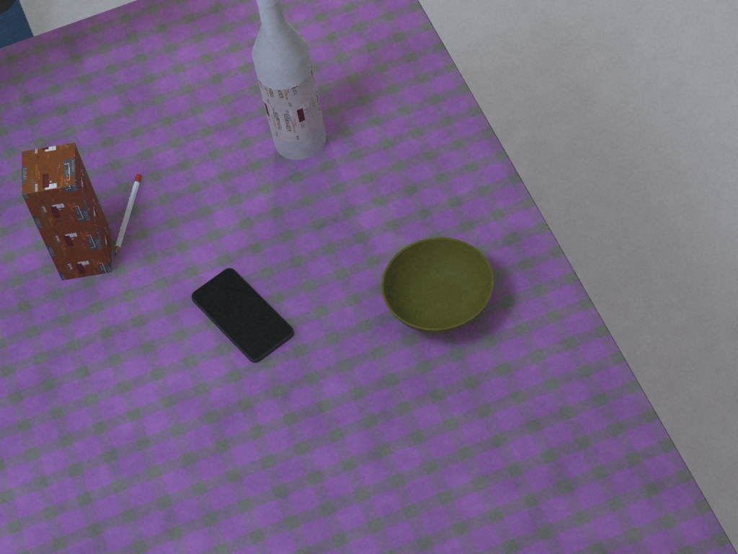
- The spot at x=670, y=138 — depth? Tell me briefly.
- 3.39 meters or so.
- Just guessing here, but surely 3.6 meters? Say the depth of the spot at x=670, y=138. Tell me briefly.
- Approximately 3.39 meters.
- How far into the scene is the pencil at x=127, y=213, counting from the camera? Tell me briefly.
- 2.3 meters or so.
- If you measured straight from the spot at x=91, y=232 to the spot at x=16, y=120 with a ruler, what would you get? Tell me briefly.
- ~0.35 meters
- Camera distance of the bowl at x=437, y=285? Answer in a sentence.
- It's 2.17 meters away.
